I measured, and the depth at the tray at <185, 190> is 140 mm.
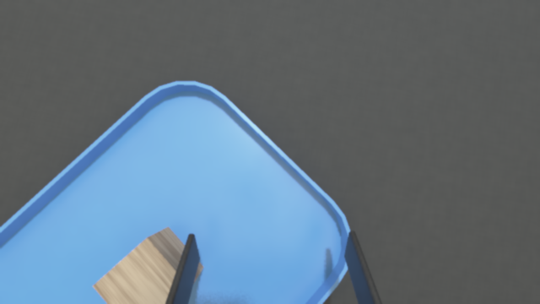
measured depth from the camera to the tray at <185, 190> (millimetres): 140
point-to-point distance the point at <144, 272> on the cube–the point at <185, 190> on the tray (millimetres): 44
